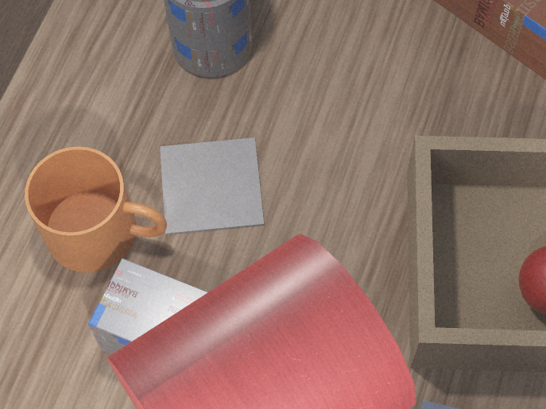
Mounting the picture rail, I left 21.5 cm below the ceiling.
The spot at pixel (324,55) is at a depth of 114.3 cm.
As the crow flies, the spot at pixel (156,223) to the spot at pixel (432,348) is 27.1 cm.
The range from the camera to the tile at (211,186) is 107.7 cm.
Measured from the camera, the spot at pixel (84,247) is 99 cm away.
